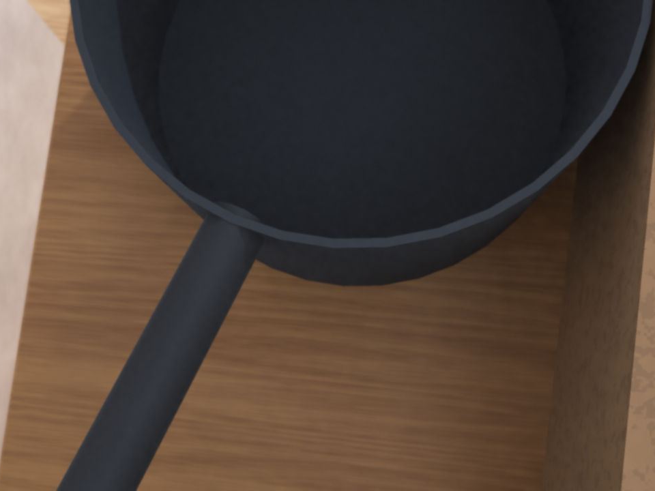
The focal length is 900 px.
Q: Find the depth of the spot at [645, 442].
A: 27.2 centimetres
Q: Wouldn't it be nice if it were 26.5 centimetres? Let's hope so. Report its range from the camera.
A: 27.2 centimetres
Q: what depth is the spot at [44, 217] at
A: 41.7 centimetres
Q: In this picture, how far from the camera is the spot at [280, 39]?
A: 42.3 centimetres
